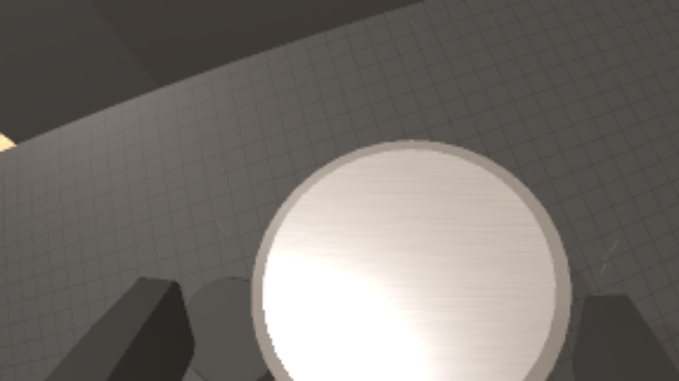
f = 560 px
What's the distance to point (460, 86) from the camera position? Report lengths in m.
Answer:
About 0.256 meters.
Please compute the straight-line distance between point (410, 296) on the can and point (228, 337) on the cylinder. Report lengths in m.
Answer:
About 0.091 meters.
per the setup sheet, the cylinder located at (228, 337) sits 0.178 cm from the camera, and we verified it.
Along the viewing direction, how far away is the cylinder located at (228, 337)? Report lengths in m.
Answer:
About 0.178 meters, going by the photo. Is 0.178 cm a typo?
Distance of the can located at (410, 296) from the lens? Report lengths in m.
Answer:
About 0.107 meters.
